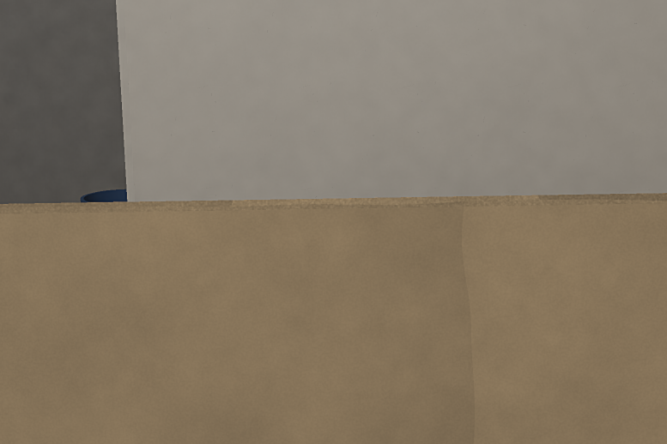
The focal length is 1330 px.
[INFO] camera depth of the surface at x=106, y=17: 3817 mm
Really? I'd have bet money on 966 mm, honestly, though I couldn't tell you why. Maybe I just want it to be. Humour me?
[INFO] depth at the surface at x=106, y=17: 3817 mm
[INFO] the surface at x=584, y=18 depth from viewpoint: 903 mm
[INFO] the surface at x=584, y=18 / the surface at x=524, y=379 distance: 441 mm
